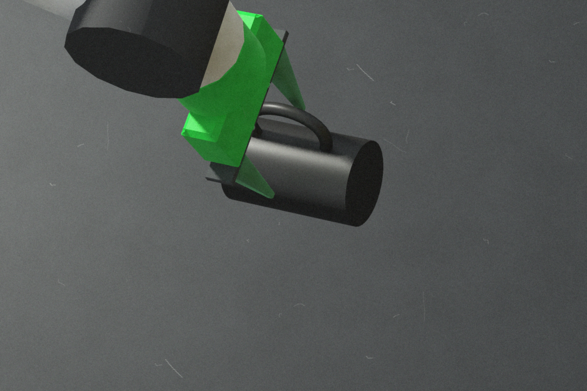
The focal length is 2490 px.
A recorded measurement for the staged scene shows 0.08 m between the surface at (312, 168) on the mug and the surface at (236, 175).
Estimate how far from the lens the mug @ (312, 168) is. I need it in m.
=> 1.47
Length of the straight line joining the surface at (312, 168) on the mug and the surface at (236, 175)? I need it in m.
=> 0.08
